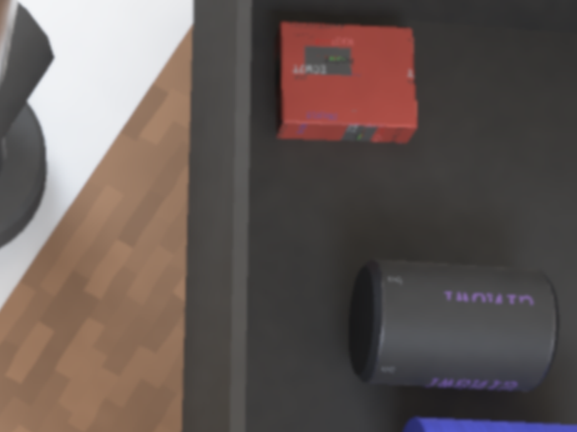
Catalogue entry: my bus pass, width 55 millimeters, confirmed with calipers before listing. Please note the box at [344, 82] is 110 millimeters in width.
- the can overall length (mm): 150
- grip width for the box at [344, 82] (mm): 110
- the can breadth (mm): 87
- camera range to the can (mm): 885
